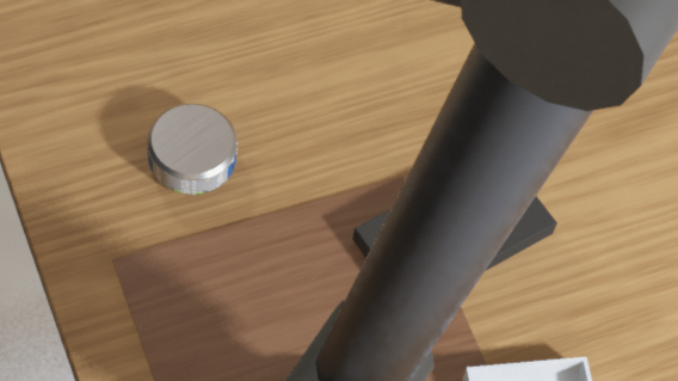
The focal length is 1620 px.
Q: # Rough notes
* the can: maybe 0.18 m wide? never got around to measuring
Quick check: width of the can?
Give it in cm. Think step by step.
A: Distance: about 152.7 cm
Edges: (148, 149), (236, 149)
Span in pixels = 236 - 148 = 88 px
True span = distance * span in pixels / focal length = 152.7 * 88 / 1620 = 8.3 cm
